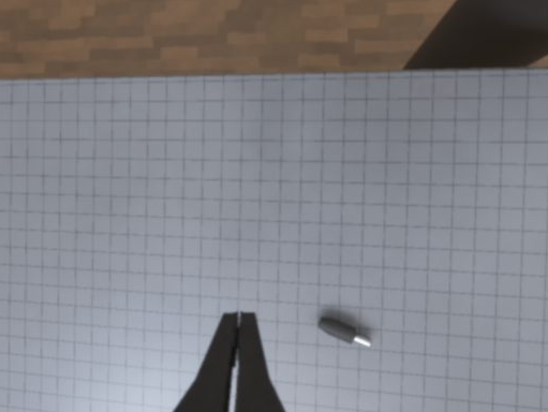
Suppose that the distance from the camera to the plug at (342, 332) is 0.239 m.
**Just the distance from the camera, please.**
0.239 m

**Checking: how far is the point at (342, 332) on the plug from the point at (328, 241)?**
0.055 m

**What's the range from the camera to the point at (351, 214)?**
0.244 m

